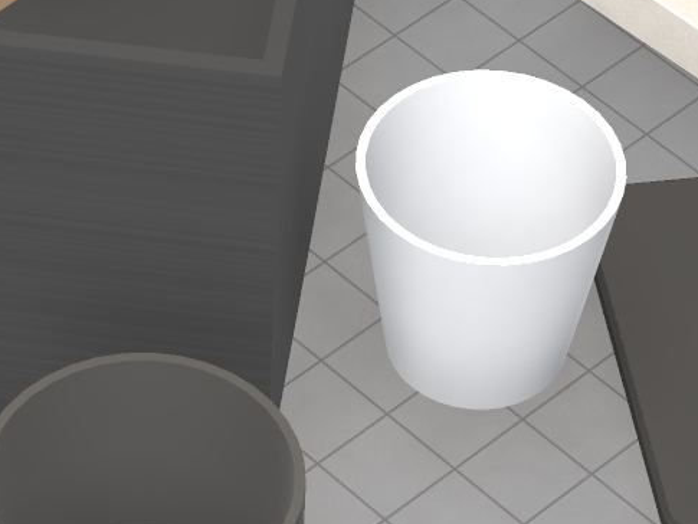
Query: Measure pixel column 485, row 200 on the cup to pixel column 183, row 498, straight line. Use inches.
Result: around 5.7 inches
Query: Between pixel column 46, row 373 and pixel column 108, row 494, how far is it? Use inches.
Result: around 1.7 inches
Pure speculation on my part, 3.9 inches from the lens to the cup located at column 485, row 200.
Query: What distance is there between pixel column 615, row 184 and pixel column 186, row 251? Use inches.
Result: around 5.4 inches
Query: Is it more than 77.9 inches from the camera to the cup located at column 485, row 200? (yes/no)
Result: no
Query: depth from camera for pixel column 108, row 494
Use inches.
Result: around 48.8 inches
